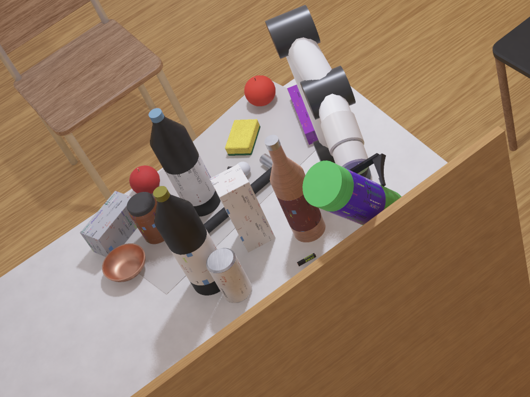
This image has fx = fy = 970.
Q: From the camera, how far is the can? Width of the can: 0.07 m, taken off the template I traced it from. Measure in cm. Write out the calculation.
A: Real size = 7.0 cm (as stated)
Edge pixels: (216, 282), (242, 268)
Apparent size = √((242 - 216)² + (282 - 268)²) = 30 px
Distance from the camera = focal length × real size / apparent size = 970 × 7.0 / 30 = 226.3 cm
